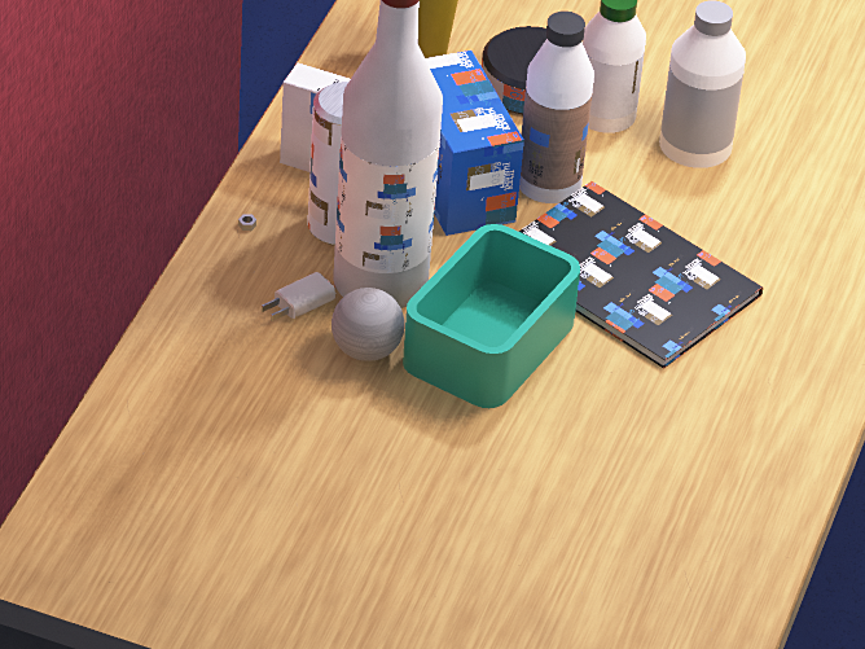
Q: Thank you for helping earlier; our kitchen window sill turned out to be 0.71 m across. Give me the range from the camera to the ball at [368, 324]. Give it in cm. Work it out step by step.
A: Physical span ≈ 5.6 cm
Edge pixels: (342, 298), (393, 350)
Span in pixels = √((393 - 342)² + (350 - 298)²) = 73 px
Focal length ≈ 3520 px
Depth = focal length · physical span / span in pixels = 3520 · 5.6 / 73 = 270.0 cm
